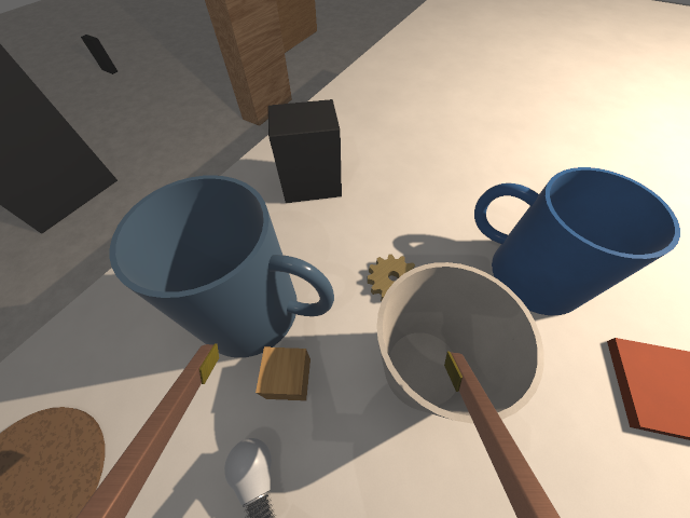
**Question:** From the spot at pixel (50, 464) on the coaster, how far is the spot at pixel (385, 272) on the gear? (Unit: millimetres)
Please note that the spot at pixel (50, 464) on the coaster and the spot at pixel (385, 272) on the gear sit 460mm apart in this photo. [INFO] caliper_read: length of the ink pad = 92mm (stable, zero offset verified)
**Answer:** 460mm

